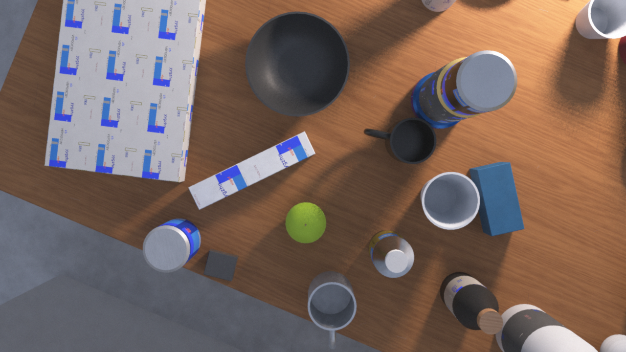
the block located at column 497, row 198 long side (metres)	0.103
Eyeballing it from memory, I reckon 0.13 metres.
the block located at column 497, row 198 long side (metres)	0.103
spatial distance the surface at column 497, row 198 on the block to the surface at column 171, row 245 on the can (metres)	0.472
